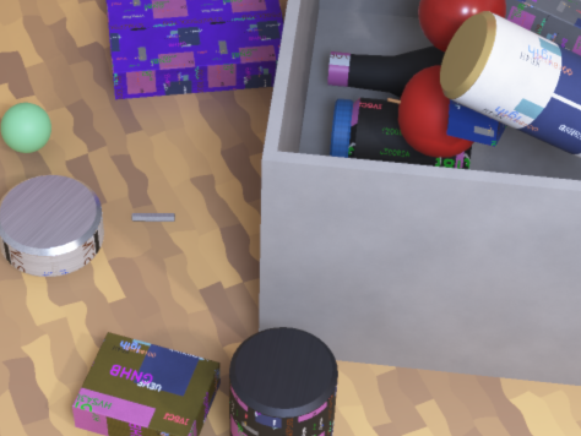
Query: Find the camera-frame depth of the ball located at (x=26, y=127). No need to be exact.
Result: 128 centimeters.
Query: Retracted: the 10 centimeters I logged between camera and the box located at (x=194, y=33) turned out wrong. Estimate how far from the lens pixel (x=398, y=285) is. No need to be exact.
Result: 110 centimeters.
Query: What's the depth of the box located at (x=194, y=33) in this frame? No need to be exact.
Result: 136 centimeters.
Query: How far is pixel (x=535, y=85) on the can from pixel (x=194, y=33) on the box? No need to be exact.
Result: 40 centimeters.
